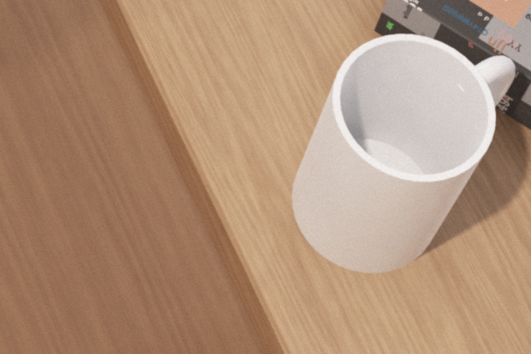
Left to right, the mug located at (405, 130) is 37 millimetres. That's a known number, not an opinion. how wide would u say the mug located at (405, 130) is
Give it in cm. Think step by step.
Real size = 3.7 cm, as given
No estimate is needed, so the answer is 3.7 cm.
